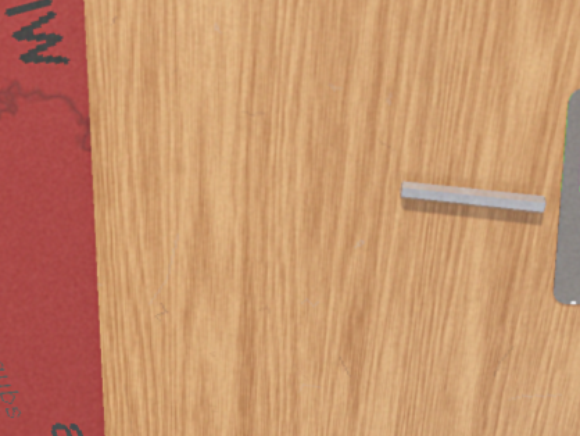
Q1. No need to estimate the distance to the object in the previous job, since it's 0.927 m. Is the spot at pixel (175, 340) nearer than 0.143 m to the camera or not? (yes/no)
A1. No

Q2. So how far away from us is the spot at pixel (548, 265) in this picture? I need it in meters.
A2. 0.17 m

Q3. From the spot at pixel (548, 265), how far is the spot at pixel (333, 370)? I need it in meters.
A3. 0.064 m

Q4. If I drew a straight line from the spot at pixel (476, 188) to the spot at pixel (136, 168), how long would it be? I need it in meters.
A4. 0.089 m

